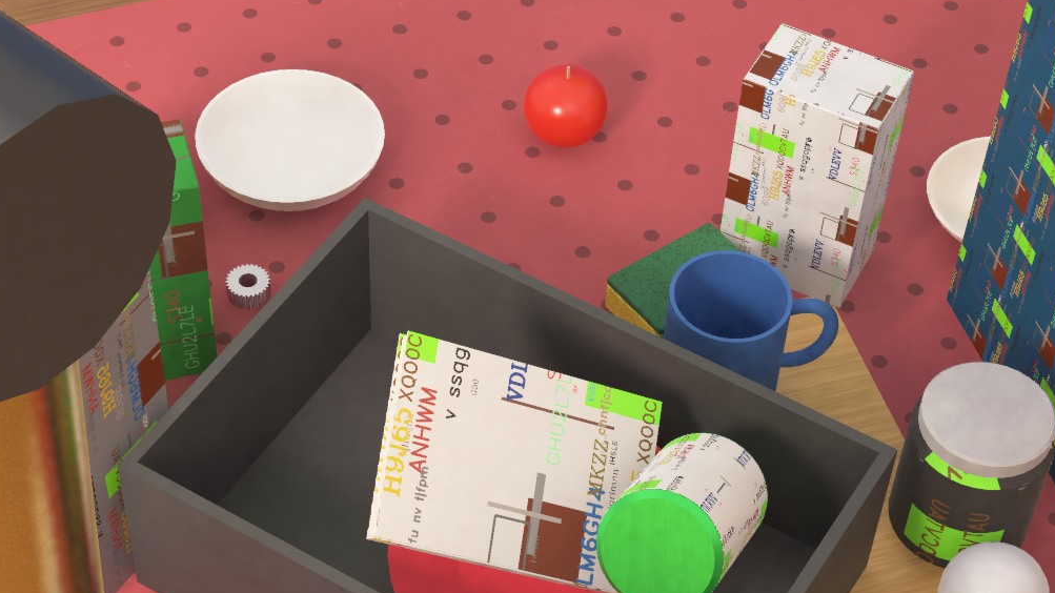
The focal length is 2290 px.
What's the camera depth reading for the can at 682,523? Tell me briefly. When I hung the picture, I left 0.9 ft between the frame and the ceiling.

Depth: 4.1 ft.

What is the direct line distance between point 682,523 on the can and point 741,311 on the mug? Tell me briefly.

1 ft or so.

